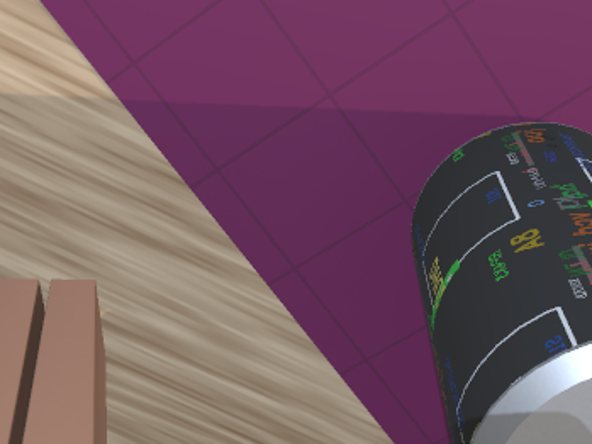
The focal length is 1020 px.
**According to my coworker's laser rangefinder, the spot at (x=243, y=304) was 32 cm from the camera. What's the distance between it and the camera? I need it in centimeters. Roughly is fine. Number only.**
32

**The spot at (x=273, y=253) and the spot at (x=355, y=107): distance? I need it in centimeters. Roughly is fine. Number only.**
5

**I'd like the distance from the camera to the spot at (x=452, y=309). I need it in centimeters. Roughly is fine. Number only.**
23

